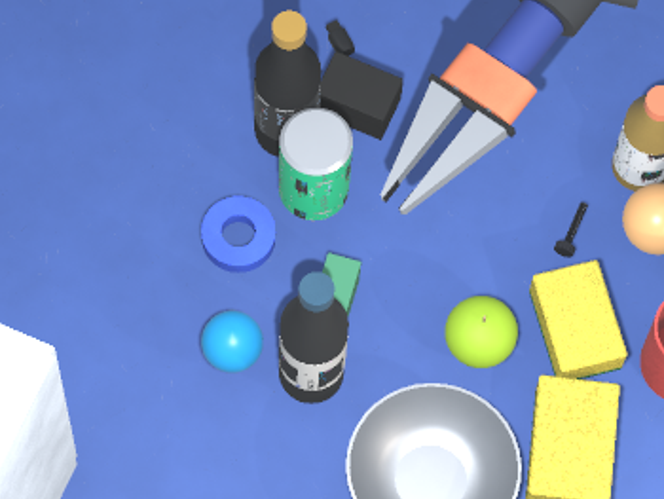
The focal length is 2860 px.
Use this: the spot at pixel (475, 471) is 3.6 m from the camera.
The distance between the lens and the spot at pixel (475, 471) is 3.6 m.
